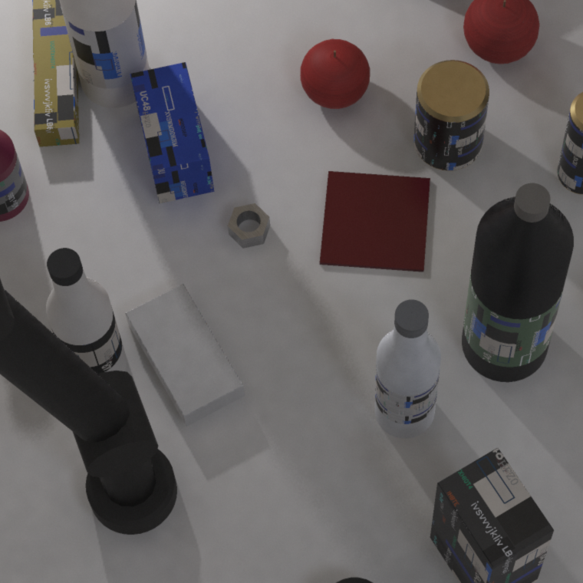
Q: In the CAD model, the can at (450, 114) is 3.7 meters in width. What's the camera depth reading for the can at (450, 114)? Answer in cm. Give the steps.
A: 3.7 meters can't be right, so I'll go by the picture.
Real size ≈ 7.1 cm
Edge pixels: (416, 111), (485, 119)
Size in pixels = √((485 - 416)² + (119 - 111)²) = 69 px
Focal length ≈ 1780 px
Distance = focal length · real size / size in pixels = 1780 · 7.1 / 69 = 183.2 cm
